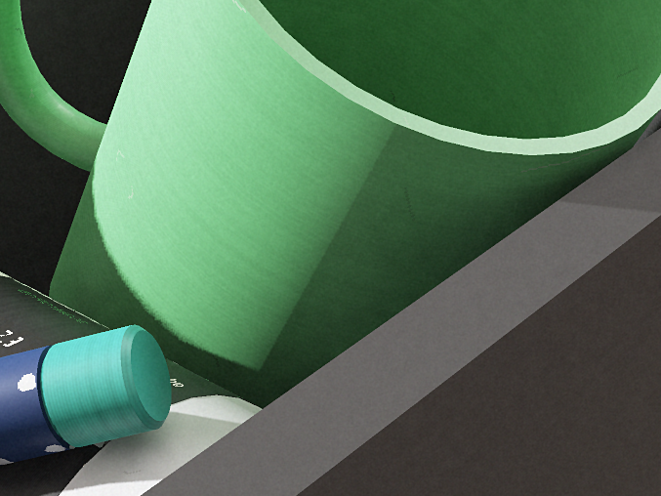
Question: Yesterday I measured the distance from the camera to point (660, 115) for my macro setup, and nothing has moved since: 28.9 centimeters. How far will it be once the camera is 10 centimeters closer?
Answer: It works out to 18.9 centimeters.

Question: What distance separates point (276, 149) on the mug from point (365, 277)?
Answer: It comes to 2.3 centimeters.

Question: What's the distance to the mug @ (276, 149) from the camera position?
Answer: The camera is 20.9 centimeters from the mug @ (276, 149).

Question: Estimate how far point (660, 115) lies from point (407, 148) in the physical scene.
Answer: It comes to 10.1 centimeters.

